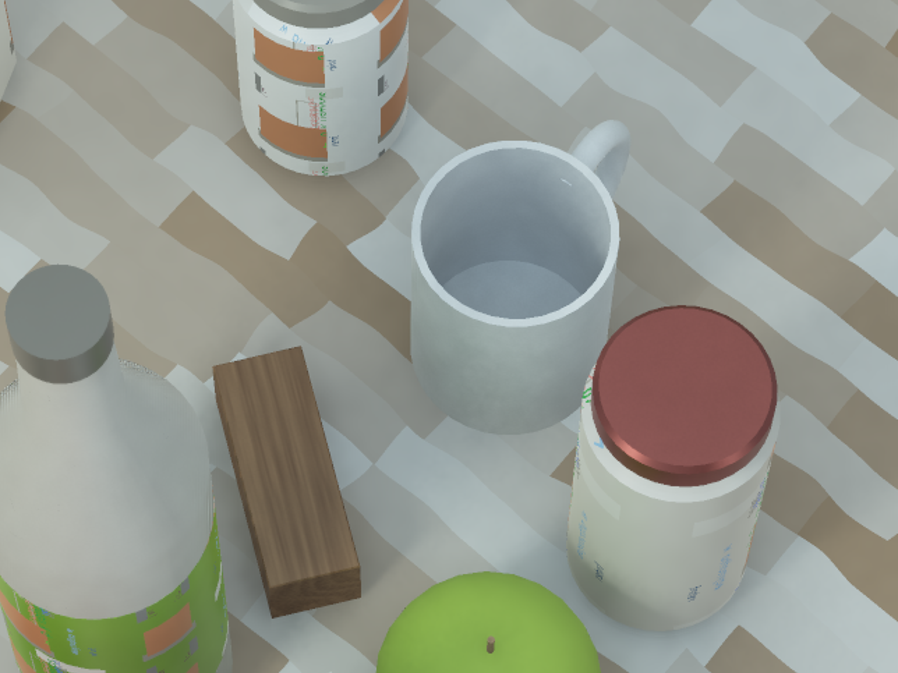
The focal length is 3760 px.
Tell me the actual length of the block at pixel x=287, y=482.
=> Estimated 0.09 m.
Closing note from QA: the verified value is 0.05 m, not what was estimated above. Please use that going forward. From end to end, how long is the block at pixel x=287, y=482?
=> That's given as 0.05 m.
